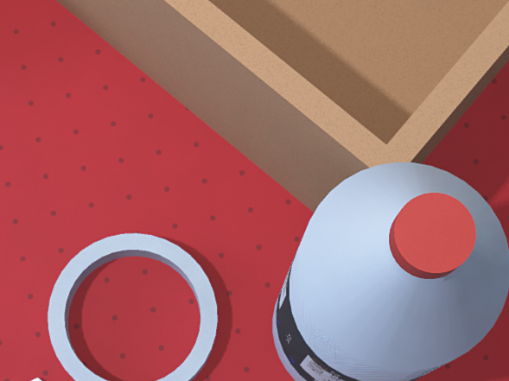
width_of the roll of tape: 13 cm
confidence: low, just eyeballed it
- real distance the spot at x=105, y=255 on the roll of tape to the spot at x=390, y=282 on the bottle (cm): 29
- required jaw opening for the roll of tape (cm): 9
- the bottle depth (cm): 58
